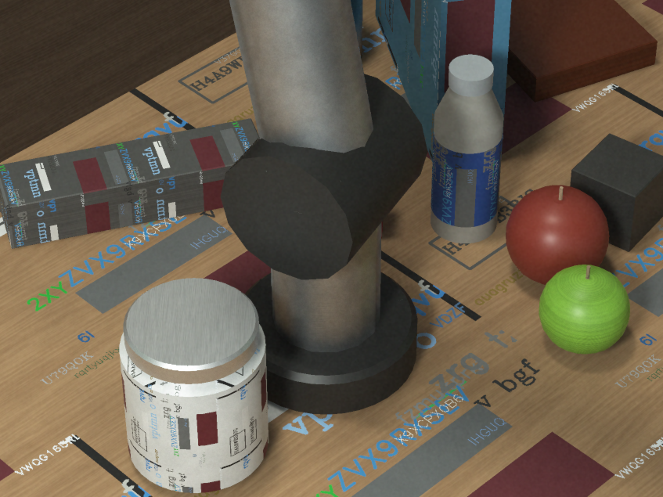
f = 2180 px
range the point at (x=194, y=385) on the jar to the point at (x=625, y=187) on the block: 0.37 m
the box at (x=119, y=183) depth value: 1.52 m
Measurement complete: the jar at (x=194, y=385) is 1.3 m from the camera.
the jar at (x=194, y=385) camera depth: 1.3 m
